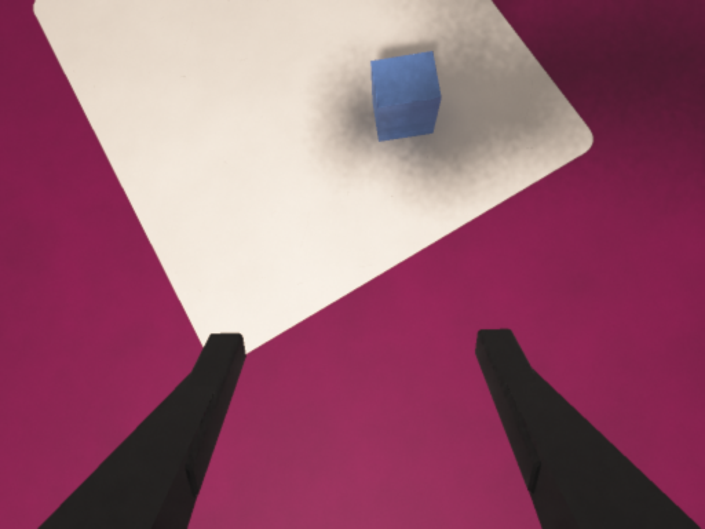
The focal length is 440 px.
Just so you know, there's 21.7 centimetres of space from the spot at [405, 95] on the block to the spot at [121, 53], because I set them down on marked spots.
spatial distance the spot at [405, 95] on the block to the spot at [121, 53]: 21.7 centimetres
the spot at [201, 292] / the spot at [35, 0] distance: 26.5 centimetres
